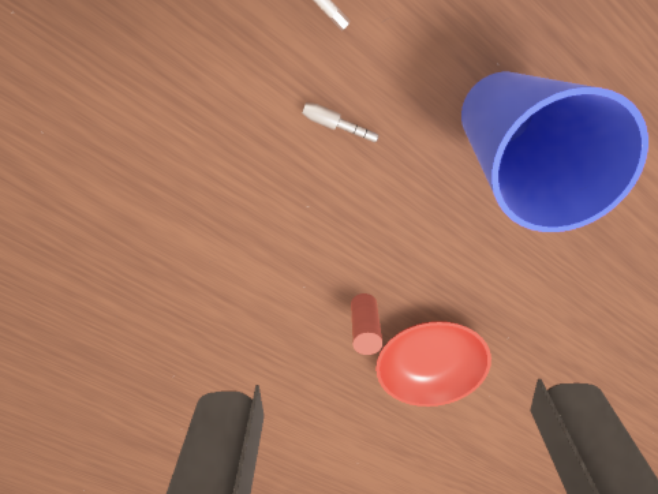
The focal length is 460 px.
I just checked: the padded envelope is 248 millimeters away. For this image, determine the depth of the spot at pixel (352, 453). 493 millimeters
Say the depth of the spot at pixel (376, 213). 347 millimeters
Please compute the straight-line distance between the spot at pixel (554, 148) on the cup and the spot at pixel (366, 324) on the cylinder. 179 millimeters
